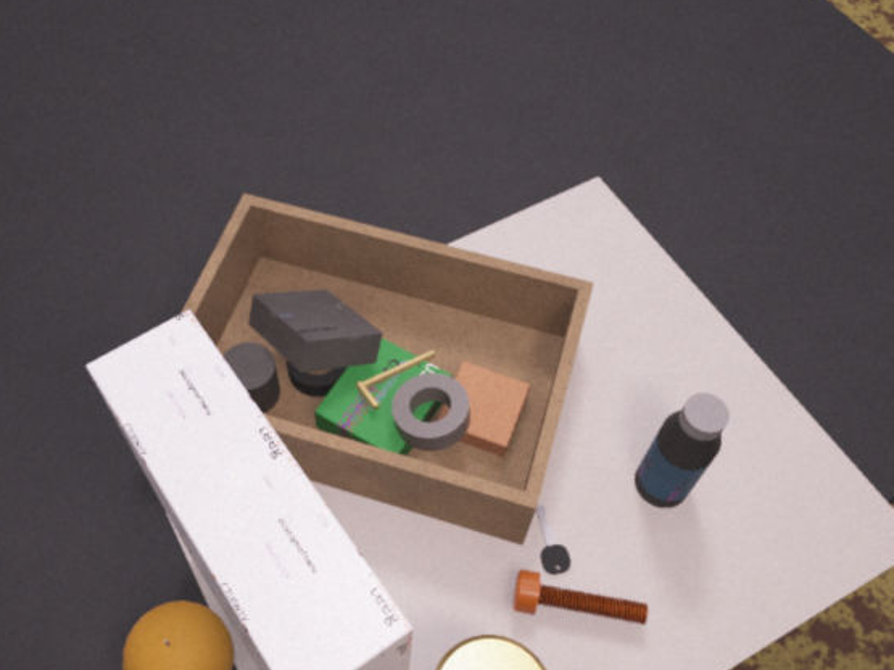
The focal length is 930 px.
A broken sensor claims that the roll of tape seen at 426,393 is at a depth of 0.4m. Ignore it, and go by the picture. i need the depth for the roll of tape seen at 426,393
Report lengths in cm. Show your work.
Real span ≈ 5.7 cm
Endpoints: (393, 412), (469, 412)
Span in pixels = 469 - 393 = 76 px
Depth = focal length · real span / span in pixels = 930 · 5.7 / 76 = 69.8 cm
